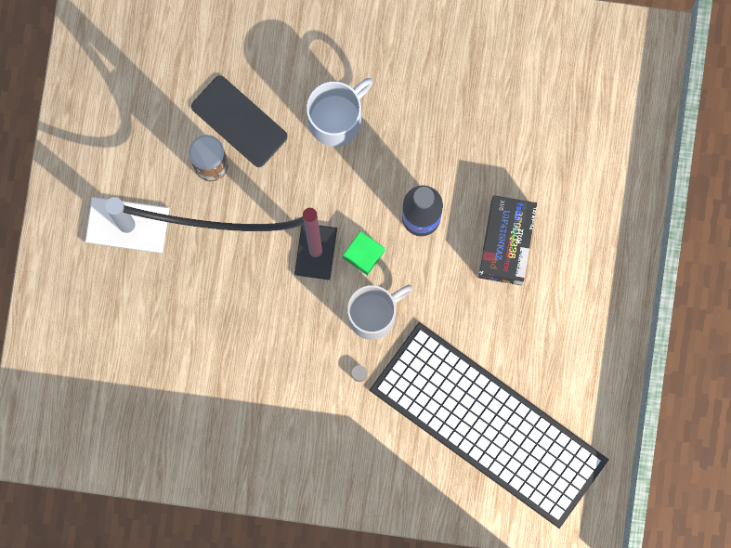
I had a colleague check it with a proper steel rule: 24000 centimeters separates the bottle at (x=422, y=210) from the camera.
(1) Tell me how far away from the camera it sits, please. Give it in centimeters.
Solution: Roughly 428 centimeters. The 24000 centimeters figure must have the wrong number or unit.
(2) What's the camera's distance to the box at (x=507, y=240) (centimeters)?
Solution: 440 centimeters
